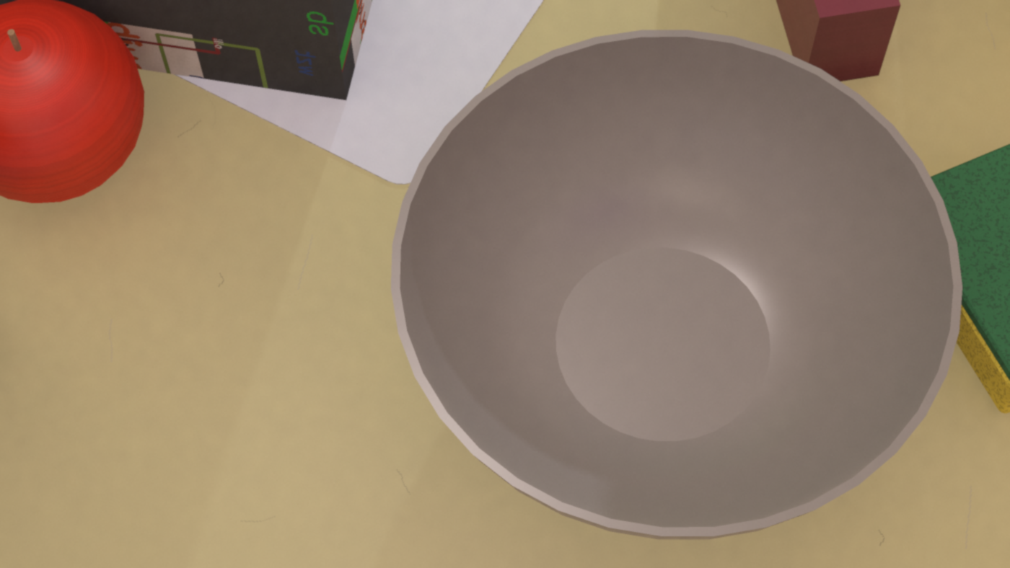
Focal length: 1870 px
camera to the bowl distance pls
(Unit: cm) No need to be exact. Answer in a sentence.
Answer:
The camera depth at the bowl is 69 cm.
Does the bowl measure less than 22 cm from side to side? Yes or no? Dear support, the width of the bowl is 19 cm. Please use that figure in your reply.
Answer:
Yes.
